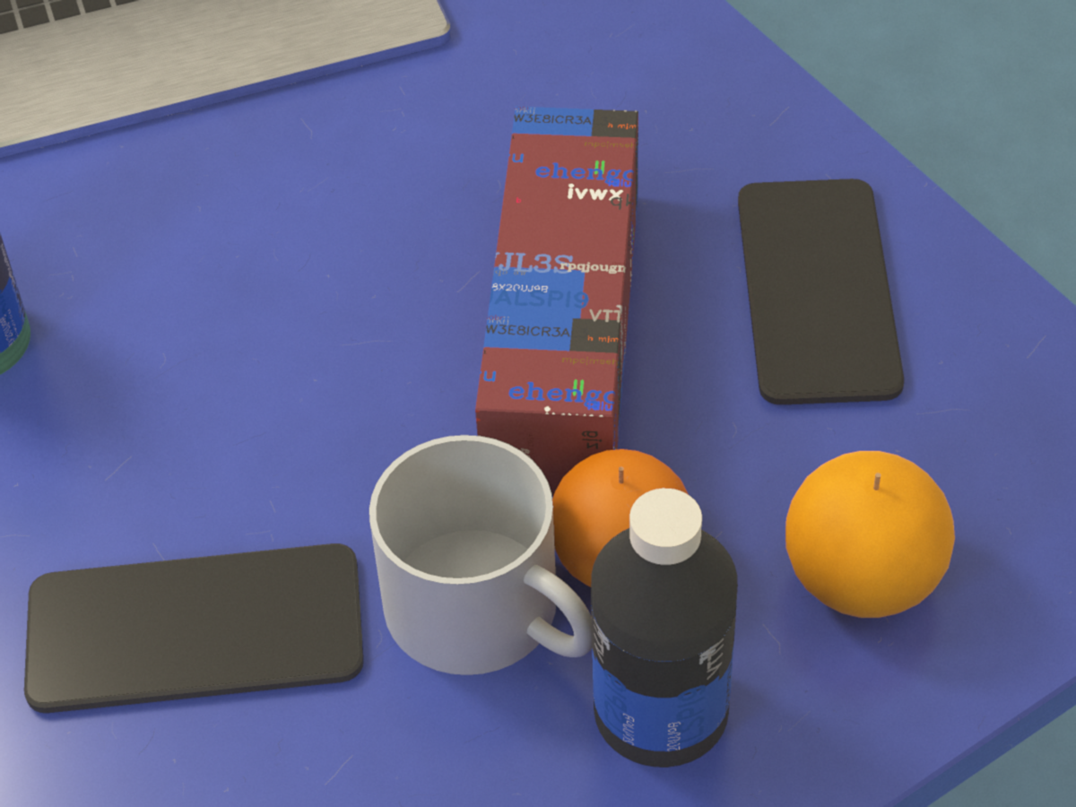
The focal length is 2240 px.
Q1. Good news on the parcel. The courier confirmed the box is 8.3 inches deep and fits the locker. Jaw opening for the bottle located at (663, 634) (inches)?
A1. 2.4

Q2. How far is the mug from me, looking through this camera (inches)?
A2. 44

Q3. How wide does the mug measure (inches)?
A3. 3.2

